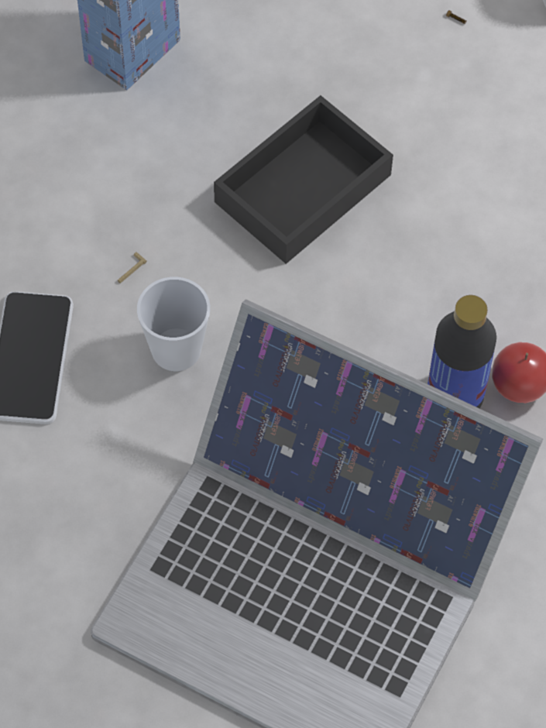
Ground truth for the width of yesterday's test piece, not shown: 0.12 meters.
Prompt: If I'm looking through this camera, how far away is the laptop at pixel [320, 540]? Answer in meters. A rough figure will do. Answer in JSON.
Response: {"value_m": 1.9}

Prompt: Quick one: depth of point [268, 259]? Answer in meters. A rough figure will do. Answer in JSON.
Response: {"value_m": 2.1}

